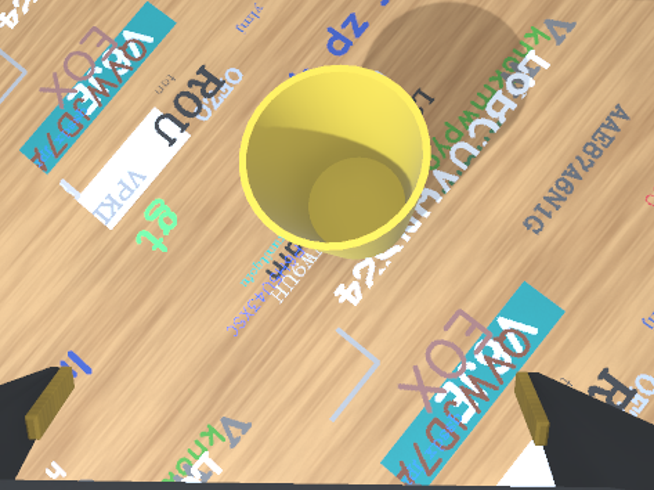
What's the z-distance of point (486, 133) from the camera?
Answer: 36.3cm
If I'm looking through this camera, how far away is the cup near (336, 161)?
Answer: 36.8cm
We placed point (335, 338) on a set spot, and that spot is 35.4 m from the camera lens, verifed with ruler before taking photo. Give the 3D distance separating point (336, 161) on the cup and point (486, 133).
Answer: 7.5cm
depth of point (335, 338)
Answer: 35.4 m can't be right. It looks like about 35.4cm.
